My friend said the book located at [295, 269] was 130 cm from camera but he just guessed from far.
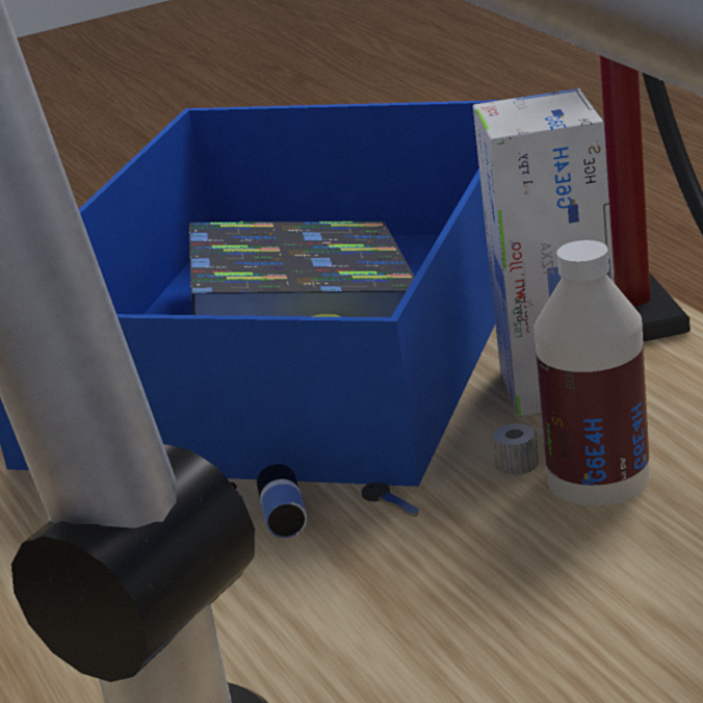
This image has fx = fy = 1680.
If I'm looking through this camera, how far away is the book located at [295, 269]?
Roughly 123.9 cm
